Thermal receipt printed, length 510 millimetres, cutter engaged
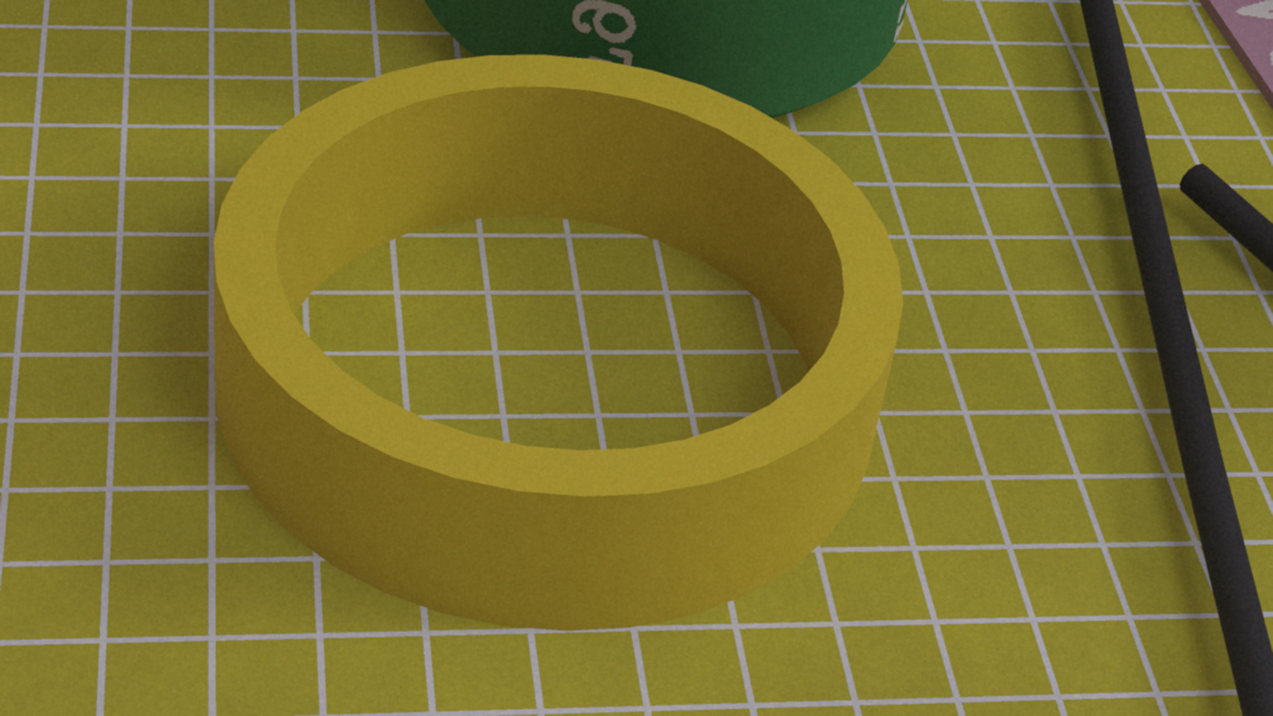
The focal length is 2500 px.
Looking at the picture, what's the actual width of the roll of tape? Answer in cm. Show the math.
Distance from the camera ≈ 32.4 cm
Edges: (214, 275), (880, 408)
Apparent span = sqrt((880 - 214)^2 + (408 - 275)^2) = 679 px
True span = distance from the camera * apparent span / focal length = 32.4 * 679 / 2500 = 8.8 cm
